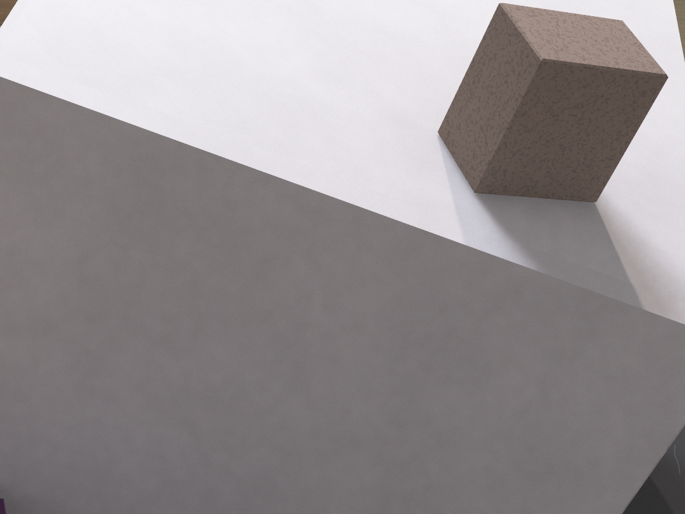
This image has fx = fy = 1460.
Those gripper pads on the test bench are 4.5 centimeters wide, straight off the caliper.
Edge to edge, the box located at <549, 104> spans 7.3 centimeters.
